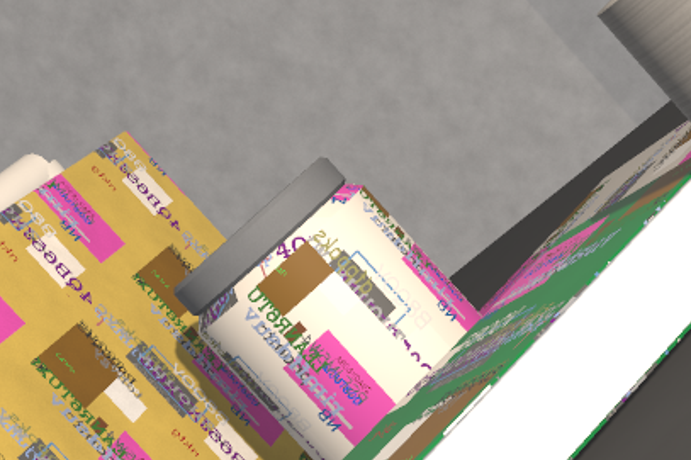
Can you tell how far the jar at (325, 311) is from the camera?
76.4 cm.

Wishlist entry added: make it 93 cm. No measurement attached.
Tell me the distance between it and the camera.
76.4 cm.

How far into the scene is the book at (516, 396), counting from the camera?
61.4 cm.

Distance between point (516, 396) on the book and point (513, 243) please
64 cm.

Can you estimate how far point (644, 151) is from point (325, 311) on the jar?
40.1 cm.

